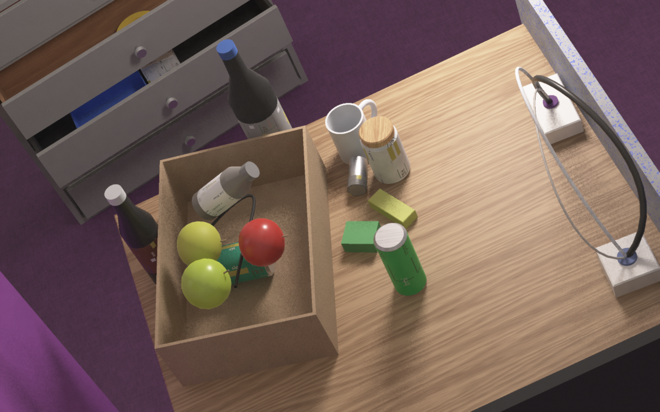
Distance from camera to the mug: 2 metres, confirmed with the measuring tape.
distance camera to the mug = 2 metres
